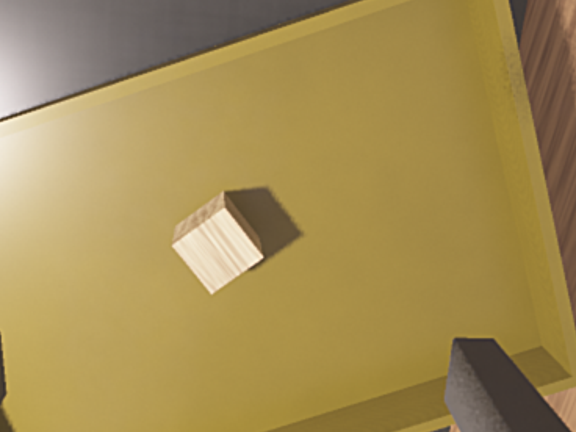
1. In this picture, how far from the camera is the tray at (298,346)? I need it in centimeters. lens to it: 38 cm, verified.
38cm
